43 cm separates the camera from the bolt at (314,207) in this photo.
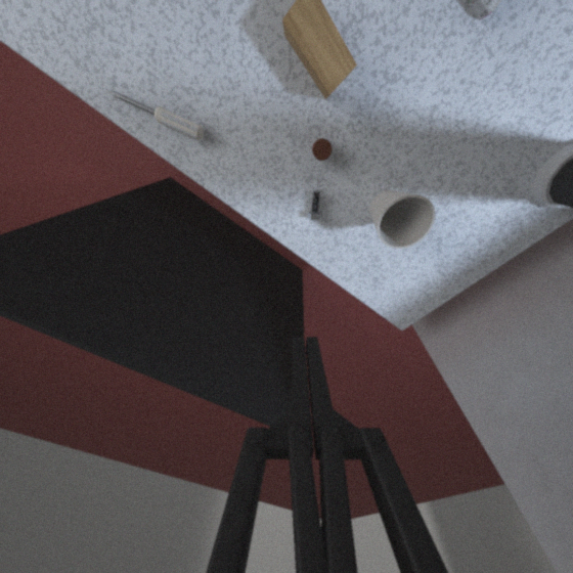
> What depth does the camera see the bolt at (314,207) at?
43 cm
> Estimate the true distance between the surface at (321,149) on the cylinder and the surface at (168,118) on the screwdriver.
24.7 cm
